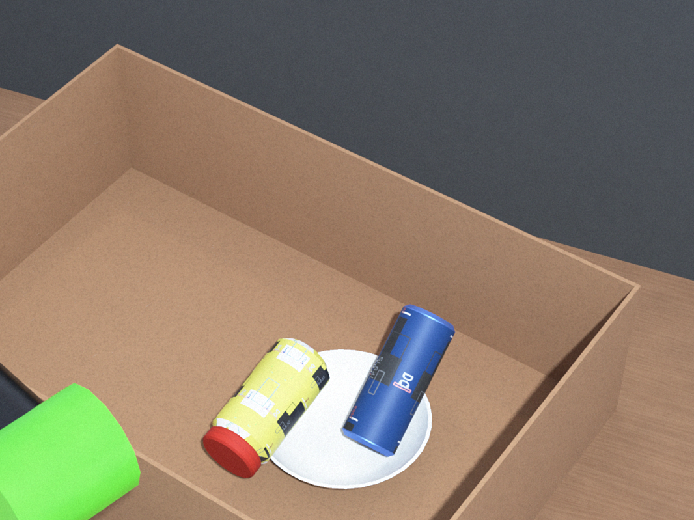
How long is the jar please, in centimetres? 13 cm
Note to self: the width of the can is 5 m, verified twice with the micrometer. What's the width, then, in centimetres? It looks closer to 5 cm, so I'd double-check that 5 m.
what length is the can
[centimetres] 13 cm
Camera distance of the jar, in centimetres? 144 cm
